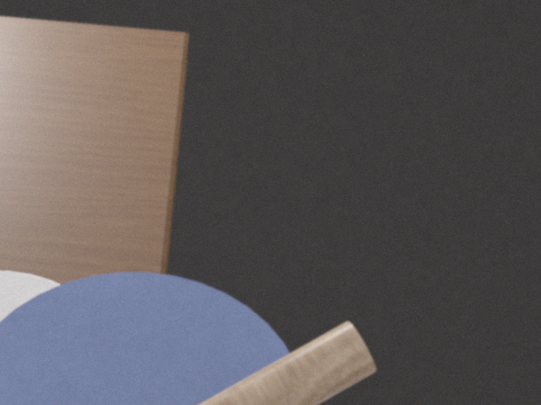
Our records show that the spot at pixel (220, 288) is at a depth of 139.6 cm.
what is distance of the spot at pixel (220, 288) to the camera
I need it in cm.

139.6 cm

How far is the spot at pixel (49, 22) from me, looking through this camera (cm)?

approximately 58.4 cm

